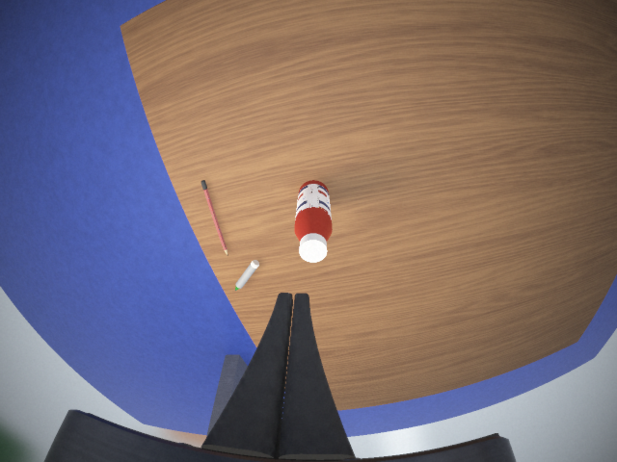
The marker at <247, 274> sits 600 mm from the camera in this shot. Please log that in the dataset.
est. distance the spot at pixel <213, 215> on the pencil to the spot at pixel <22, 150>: 2627 mm
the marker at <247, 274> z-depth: 600 mm
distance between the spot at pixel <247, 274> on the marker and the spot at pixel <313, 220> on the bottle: 278 mm
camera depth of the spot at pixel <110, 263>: 2121 mm
